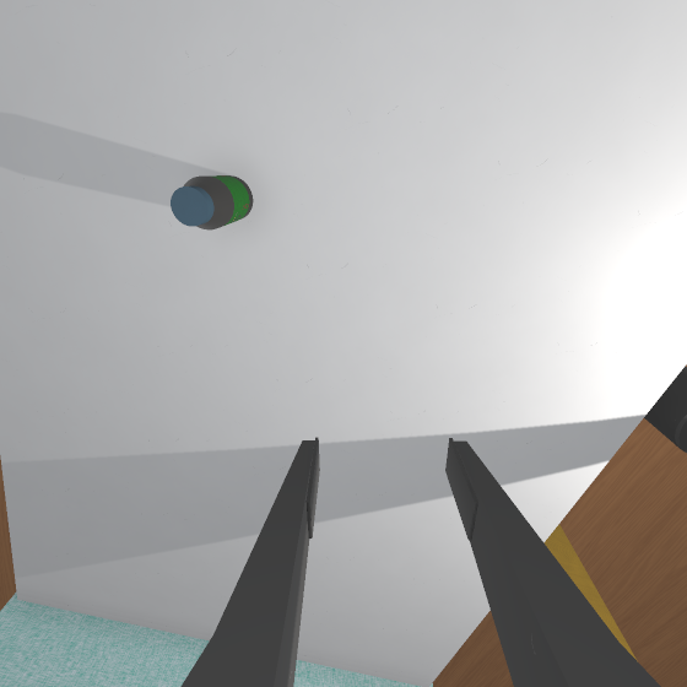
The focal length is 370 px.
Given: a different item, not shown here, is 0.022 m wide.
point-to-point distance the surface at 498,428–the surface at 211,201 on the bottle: 0.442 m
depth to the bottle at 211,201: 0.302 m
